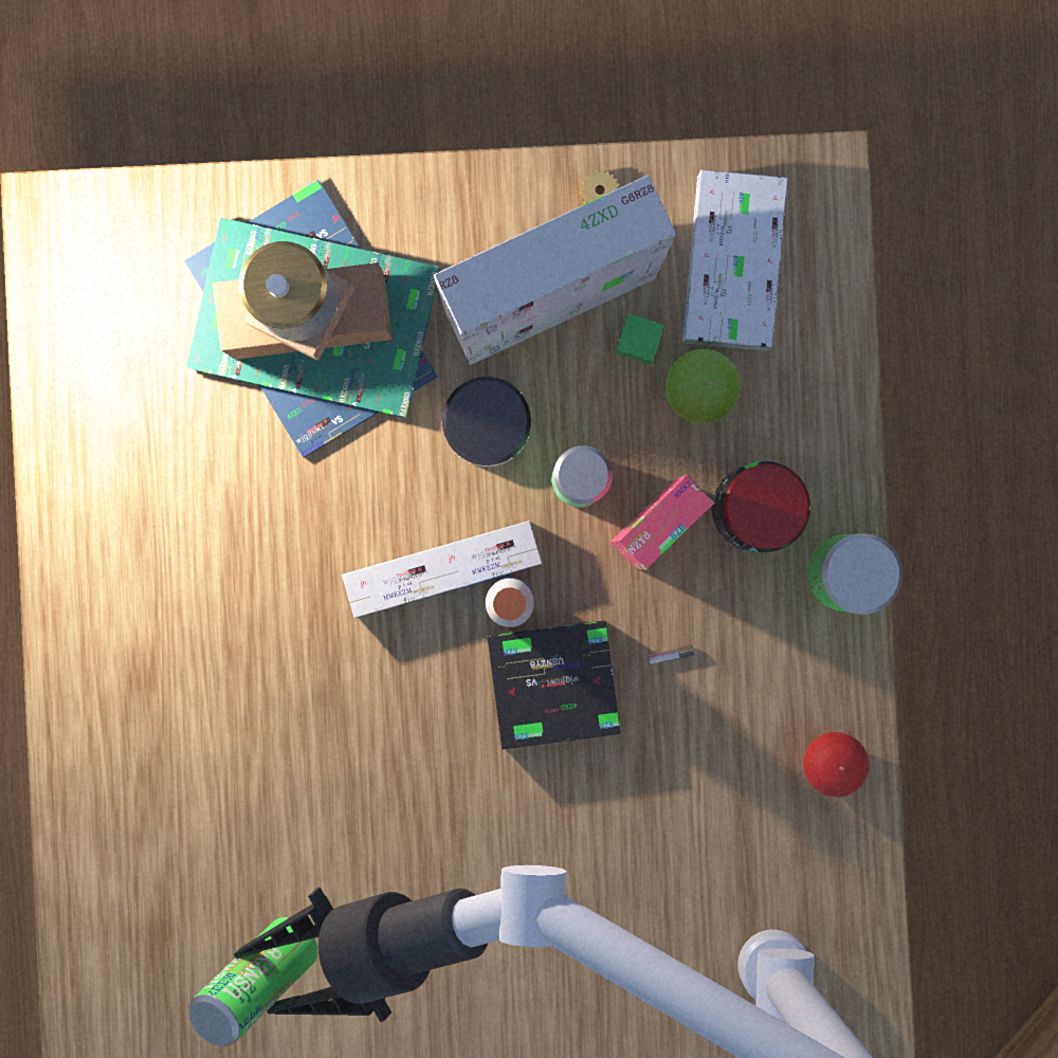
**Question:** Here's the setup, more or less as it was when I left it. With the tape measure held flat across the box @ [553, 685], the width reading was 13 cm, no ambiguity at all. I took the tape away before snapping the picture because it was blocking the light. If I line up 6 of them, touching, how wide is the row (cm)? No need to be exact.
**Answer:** It works out to 78 cm.

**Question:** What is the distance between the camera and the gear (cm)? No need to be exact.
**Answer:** The depth is 228 cm.

